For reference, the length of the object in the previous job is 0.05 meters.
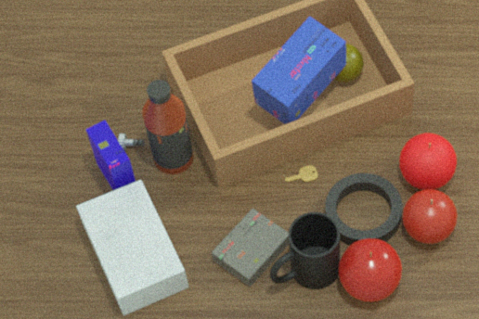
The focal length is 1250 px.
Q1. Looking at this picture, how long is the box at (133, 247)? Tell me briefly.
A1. The span of the box at (133, 247) along its longest direction is 0.16 meters.

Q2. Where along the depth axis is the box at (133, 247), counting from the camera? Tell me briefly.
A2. The depth of the box at (133, 247) is 1.63 meters.

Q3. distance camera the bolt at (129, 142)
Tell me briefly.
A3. The distance from the camera to the bolt at (129, 142) is 1.76 meters.

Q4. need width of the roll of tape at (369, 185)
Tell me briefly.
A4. Measured across, the roll of tape at (369, 185) comes to 0.1 meters.

